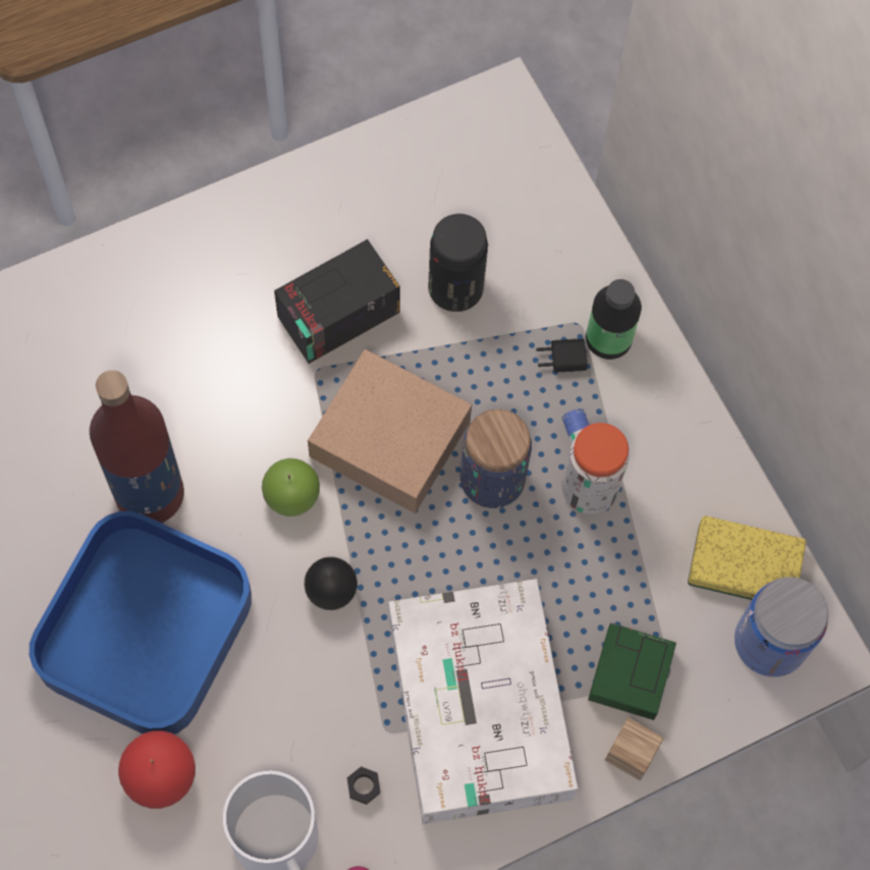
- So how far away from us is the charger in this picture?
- 2.08 meters.
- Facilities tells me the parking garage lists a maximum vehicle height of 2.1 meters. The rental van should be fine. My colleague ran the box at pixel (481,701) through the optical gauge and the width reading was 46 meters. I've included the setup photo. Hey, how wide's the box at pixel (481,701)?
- That 46 meters doesn't fit this picture. I'd estimate 0.16 meters.
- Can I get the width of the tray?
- 0.2 meters.
